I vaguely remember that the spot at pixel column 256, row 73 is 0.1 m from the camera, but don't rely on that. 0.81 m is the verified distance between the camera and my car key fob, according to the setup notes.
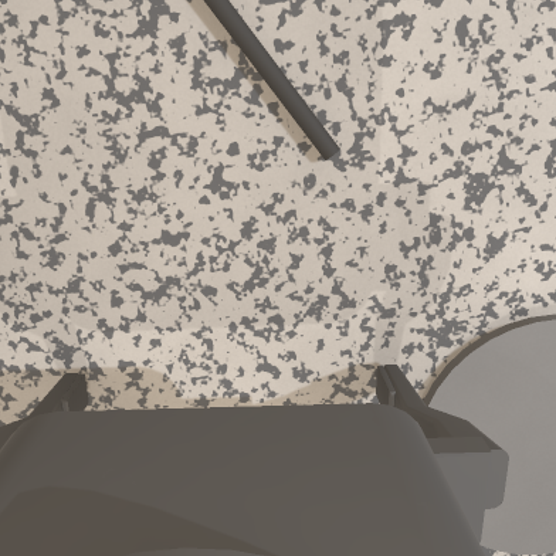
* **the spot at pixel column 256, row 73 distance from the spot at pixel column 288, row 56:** 0.01 m
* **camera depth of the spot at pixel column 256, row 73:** 0.13 m
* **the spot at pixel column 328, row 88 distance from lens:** 0.14 m
